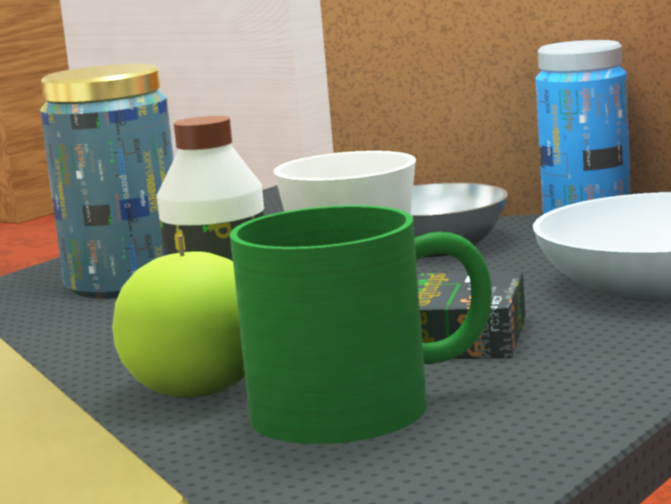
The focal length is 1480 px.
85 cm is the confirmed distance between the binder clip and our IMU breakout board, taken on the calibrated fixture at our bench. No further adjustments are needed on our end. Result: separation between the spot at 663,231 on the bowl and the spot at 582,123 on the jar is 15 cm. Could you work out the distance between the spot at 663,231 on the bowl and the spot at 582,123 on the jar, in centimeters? I get 15 centimetres.
